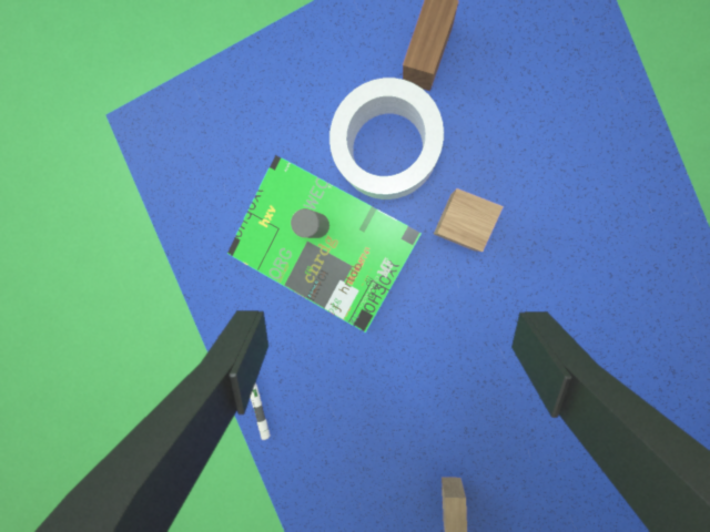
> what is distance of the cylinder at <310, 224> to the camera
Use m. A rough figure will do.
Approx. 0.34 metres.
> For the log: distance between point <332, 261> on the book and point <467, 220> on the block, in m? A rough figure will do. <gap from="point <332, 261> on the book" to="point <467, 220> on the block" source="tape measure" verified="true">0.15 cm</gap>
That 0.15 cm doesn't fit this picture. I'd estimate 0.15 metres.
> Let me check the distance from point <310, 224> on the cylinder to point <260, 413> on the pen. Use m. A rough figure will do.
Approx. 0.24 metres.
